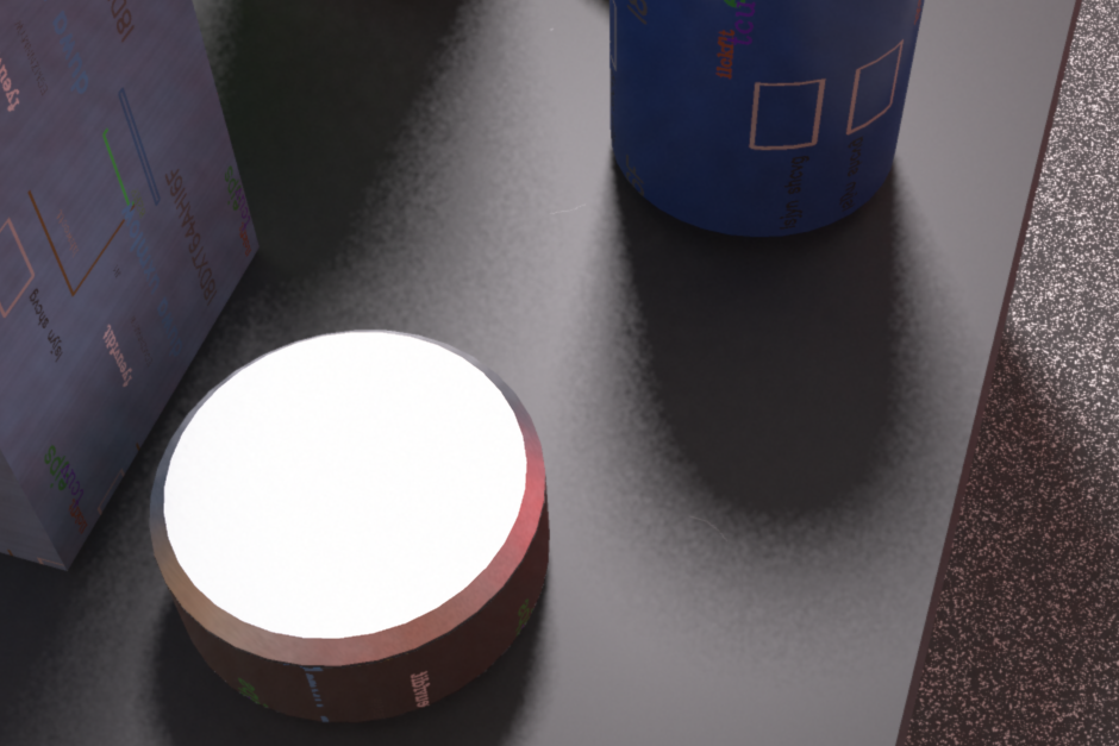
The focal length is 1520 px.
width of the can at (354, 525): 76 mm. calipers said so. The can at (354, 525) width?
76 mm
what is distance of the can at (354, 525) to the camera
295 mm
